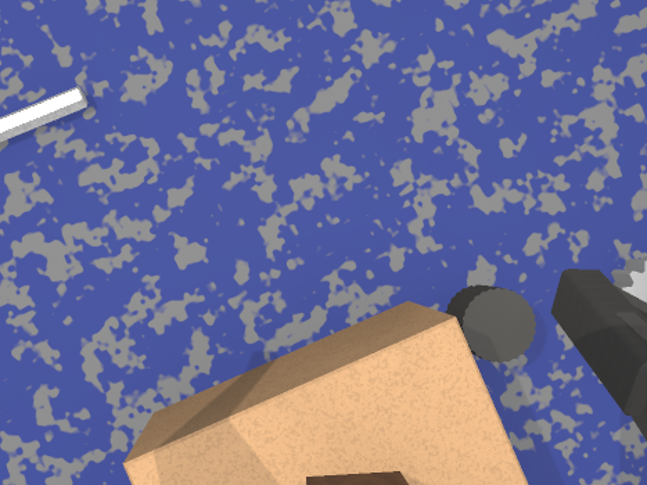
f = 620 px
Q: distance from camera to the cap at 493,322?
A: ~20 cm
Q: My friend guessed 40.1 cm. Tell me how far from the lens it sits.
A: ~20 cm
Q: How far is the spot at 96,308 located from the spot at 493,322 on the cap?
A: ~13 cm
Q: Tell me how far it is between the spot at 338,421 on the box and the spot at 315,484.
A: ~1.6 cm
